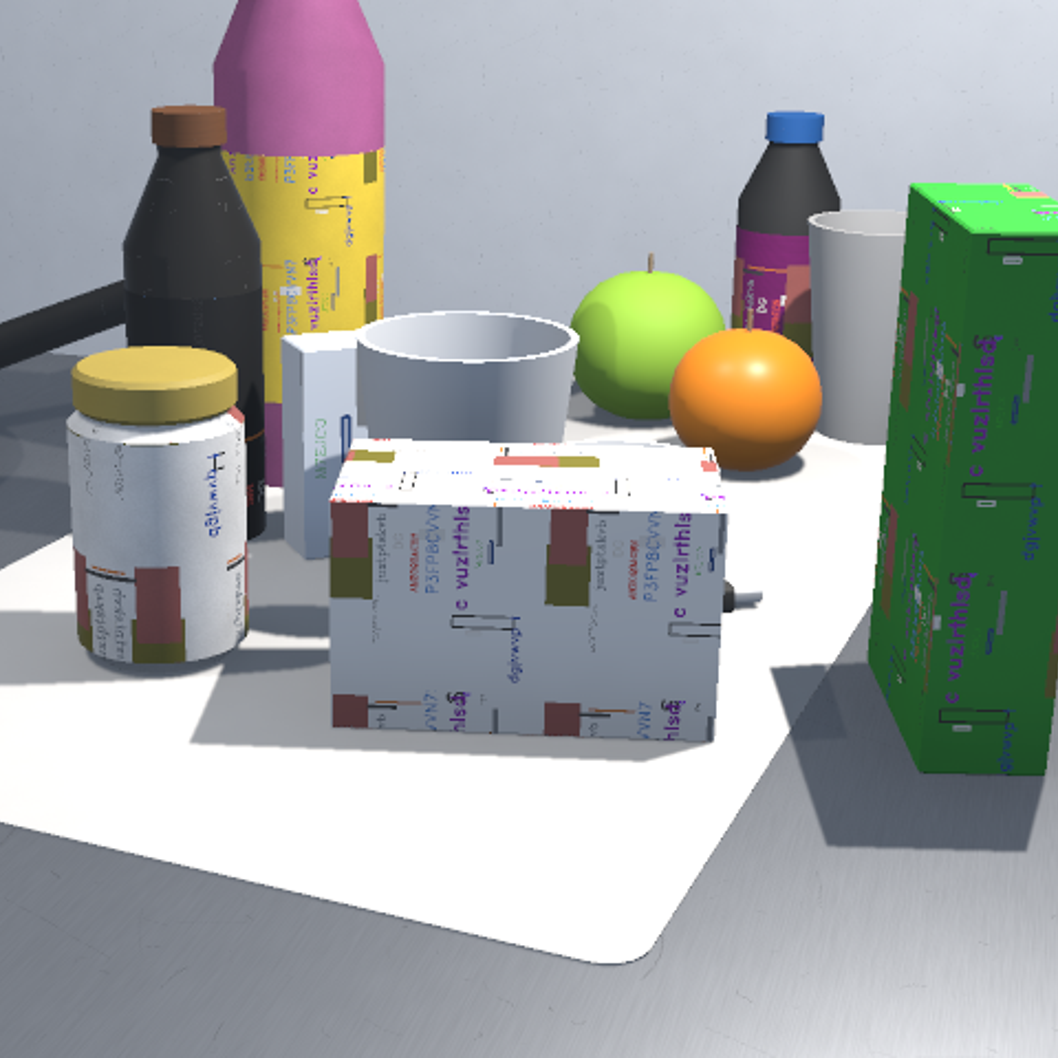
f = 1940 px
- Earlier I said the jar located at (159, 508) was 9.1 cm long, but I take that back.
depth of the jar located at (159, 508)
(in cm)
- 65.6 cm.
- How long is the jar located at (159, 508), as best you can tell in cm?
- 11.3 cm.
